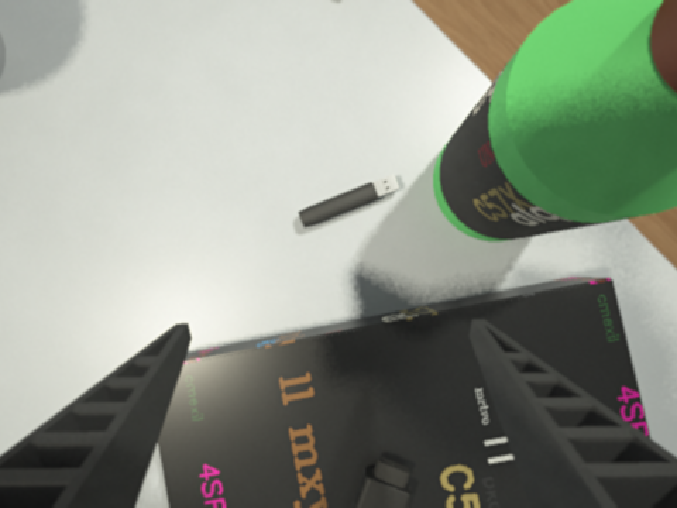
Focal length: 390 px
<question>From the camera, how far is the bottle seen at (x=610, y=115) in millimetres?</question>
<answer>94 mm</answer>
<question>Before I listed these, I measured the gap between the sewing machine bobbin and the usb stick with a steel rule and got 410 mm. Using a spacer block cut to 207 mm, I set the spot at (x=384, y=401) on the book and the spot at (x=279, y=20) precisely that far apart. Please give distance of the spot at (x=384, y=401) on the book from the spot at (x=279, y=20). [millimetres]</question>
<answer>207 mm</answer>
